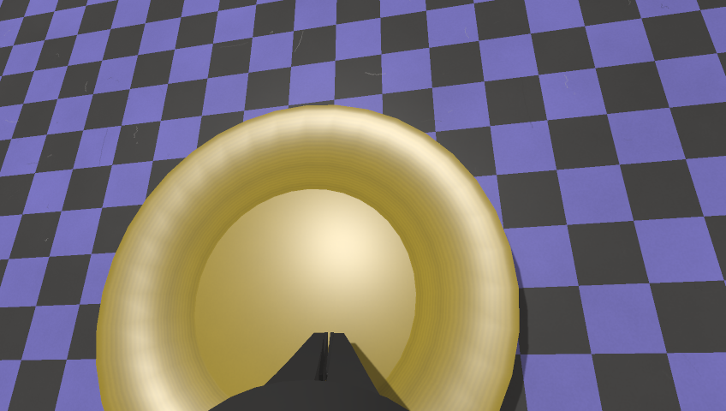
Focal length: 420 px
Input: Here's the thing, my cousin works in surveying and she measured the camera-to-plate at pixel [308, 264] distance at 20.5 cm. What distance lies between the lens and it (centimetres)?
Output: 20.5
